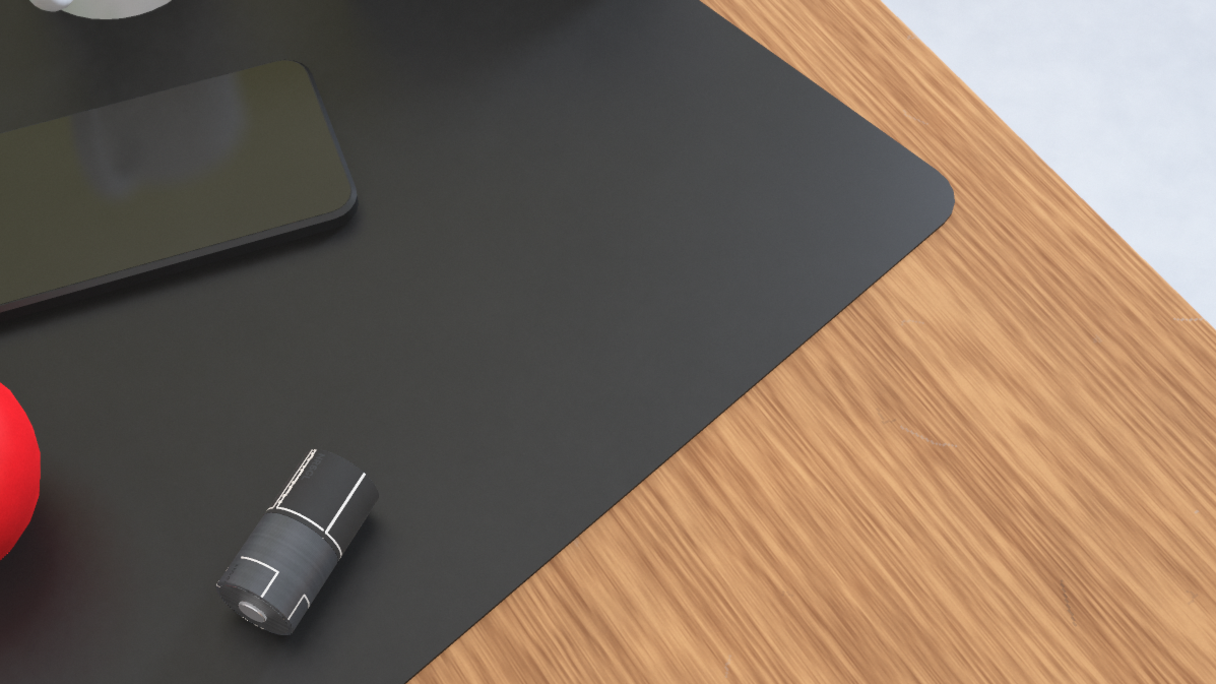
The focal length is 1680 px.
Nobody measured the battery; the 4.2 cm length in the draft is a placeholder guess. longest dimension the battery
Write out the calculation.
Distance from the camera ≈ 49.0 cm
Opposite edges: (247, 619), (351, 463)
Apparent size = √((351 − 247)² + (619 − 463)²) = 187 px
Physical size = distance from the camera × apparent size ÷ focal length = 49.0 × 187 ÷ 1680 = 5.5 cm
